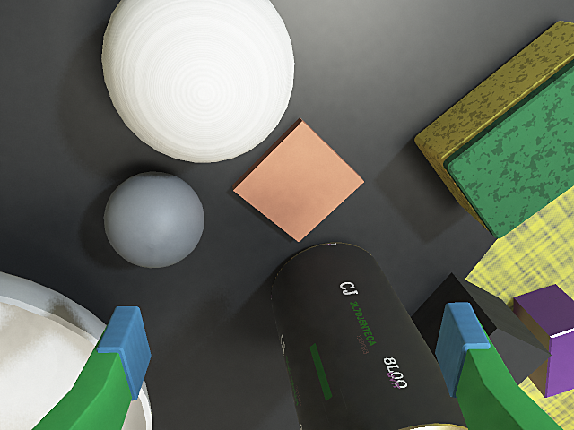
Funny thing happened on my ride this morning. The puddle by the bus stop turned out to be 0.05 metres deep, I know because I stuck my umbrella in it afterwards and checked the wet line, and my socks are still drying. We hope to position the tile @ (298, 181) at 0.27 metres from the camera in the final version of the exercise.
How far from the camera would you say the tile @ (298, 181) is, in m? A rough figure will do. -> Roughly 0.23 metres
